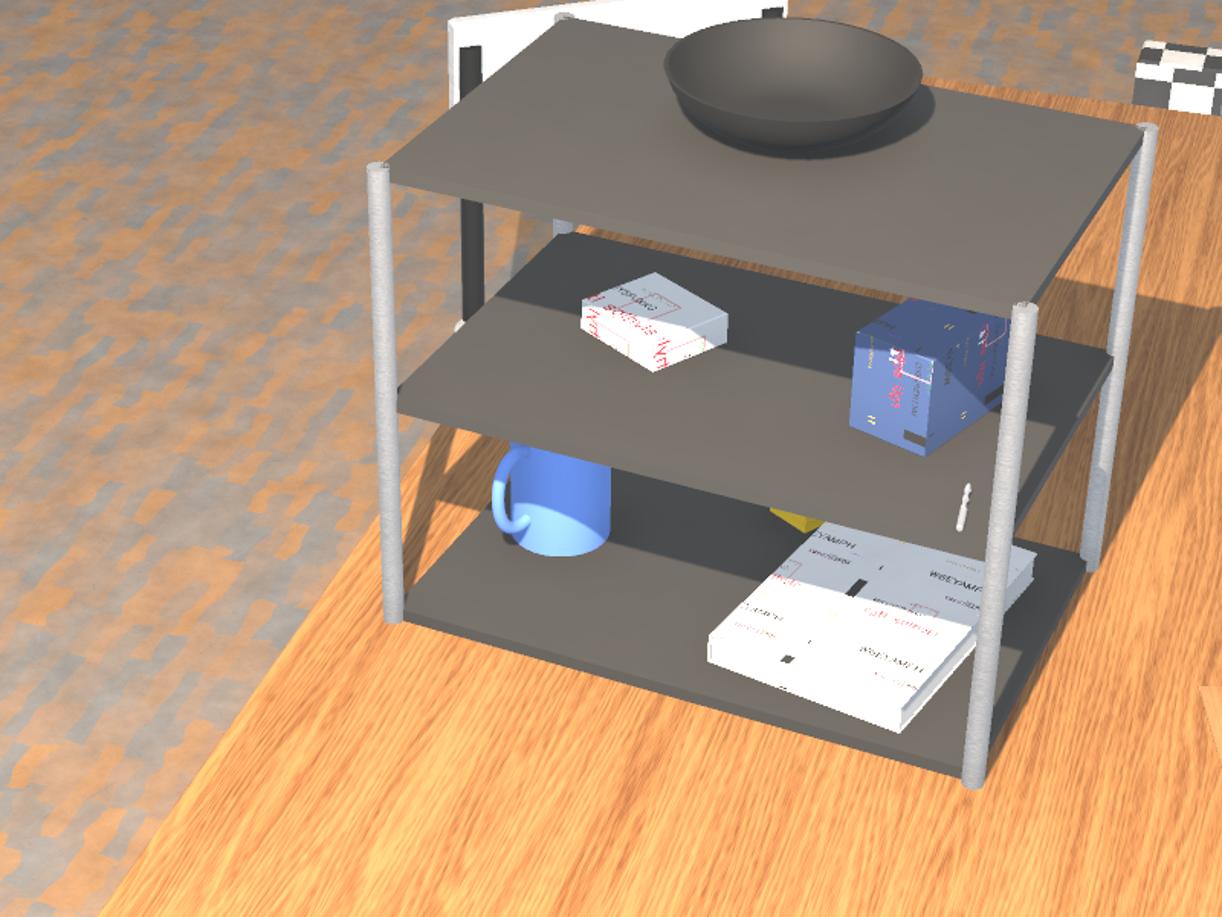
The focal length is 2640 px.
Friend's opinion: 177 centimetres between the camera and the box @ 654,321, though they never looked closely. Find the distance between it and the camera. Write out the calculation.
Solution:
True size ~ 9.2 cm
Opposite edges: (602, 292), (704, 351)
Size in the image = sqrt((704 - 602)**2 + (351 - 292)**2) = 118 px
Depth = focal length * true size / size in the image = 2640 * 9.2 / 118 = 205.8 cm
